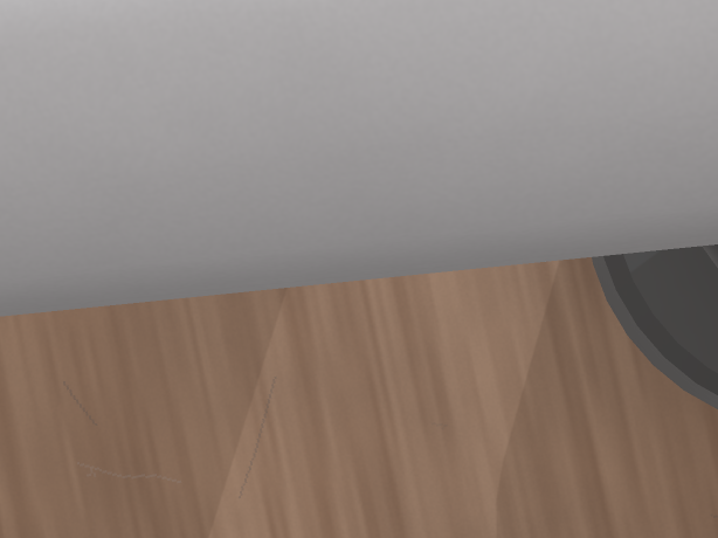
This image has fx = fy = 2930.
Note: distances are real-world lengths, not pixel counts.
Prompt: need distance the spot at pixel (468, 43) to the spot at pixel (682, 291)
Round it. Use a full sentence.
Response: A string stretched from the spot at pixel (468, 43) to the spot at pixel (682, 291) would measure 38 cm.

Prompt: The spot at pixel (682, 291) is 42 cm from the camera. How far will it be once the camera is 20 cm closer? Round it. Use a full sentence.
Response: That comes to 22 cm.

